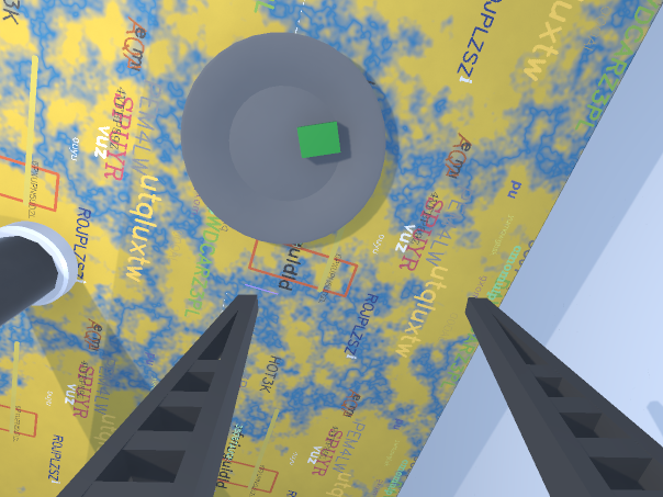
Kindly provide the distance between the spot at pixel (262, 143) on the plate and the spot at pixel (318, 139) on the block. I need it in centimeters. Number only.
5.8
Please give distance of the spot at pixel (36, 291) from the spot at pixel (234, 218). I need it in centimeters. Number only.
20.2
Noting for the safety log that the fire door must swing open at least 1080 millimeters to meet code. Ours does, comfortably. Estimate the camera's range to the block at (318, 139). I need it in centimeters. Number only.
35.9
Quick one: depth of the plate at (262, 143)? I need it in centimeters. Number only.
37.8
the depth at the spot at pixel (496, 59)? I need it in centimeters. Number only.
36.1
